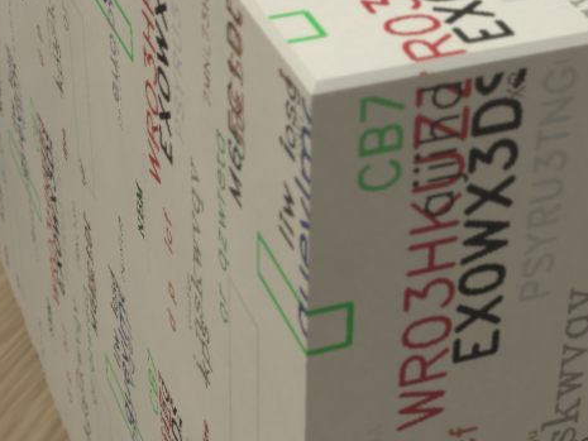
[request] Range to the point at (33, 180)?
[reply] 0.29 m.
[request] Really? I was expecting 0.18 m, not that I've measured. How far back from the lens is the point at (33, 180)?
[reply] 0.29 m.
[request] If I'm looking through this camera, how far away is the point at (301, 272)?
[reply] 0.15 m.
